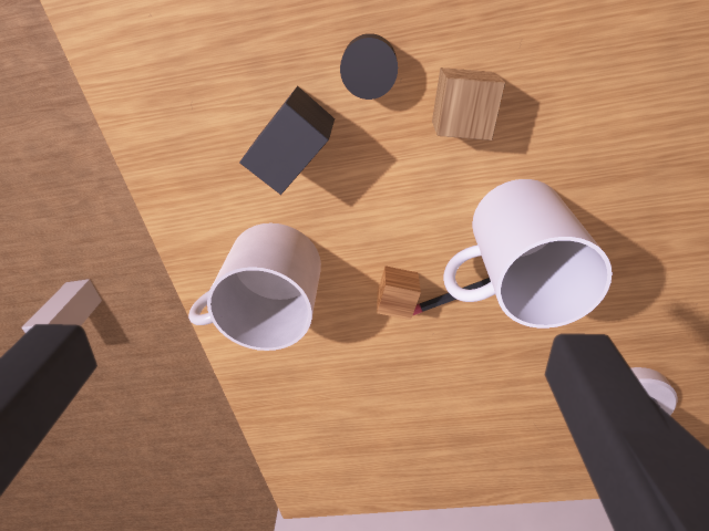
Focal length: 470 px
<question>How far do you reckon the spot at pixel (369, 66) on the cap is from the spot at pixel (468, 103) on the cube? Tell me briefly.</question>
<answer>Roughly 7.6 cm in a straight line.</answer>
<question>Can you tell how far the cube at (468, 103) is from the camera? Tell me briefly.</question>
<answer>Somewhere near 33.7 cm.</answer>
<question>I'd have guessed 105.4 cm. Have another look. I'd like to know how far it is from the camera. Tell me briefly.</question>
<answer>Somewhere near 33.7 cm.</answer>
